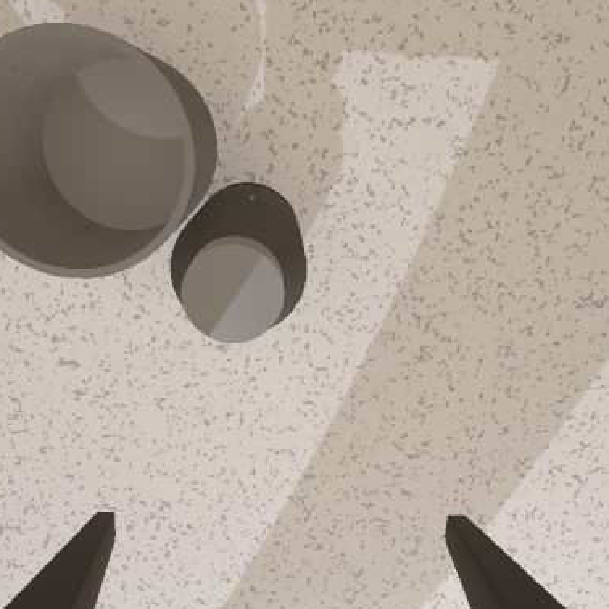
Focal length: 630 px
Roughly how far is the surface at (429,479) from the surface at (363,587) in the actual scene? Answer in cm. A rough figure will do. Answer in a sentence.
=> My estimate is 7 centimetres.
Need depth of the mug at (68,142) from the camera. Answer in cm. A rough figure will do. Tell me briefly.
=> Maybe 26 centimetres.
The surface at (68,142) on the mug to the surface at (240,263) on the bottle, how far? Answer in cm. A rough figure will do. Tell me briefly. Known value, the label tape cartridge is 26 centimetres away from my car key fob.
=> roughly 13 centimetres
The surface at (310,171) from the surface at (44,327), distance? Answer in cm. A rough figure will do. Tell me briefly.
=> Close to 14 centimetres.
